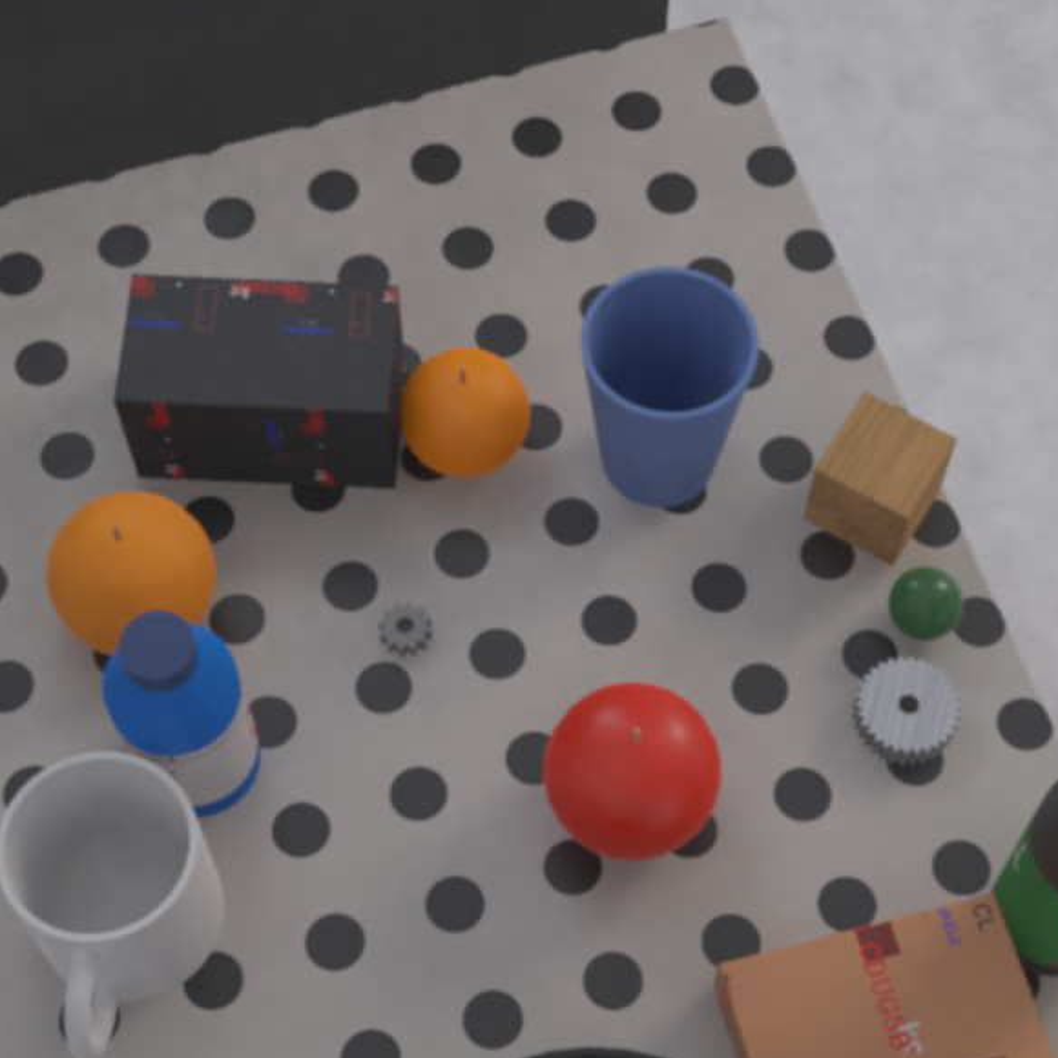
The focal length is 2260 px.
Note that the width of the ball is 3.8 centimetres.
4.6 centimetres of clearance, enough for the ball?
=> yep
